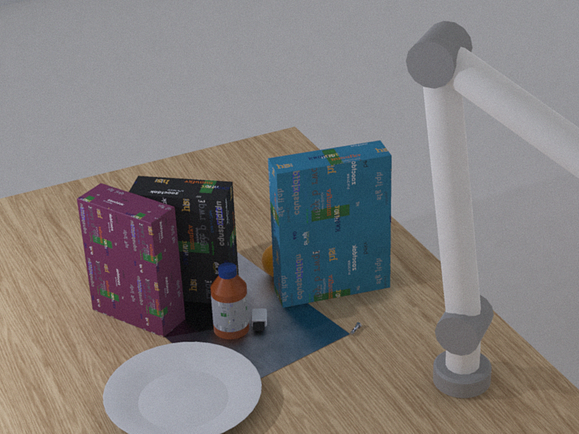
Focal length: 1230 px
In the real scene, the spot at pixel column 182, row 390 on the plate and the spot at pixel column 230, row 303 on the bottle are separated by 17 cm, point to point.
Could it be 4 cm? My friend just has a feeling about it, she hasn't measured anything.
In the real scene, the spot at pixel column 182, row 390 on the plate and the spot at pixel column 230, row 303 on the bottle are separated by 17 cm, point to point.
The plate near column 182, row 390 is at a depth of 193 cm.
